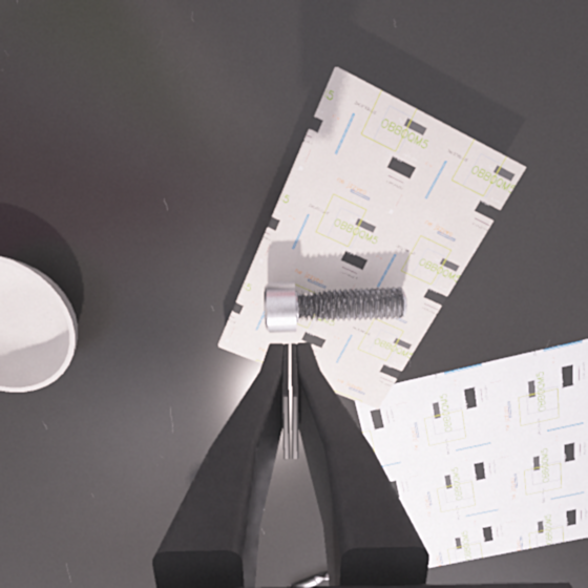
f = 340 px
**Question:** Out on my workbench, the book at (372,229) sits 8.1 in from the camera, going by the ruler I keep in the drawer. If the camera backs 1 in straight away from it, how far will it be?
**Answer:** 9.1 in

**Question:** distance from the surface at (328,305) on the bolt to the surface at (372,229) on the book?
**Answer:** 2.1 in

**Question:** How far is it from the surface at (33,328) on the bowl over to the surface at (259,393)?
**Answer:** 9.3 in

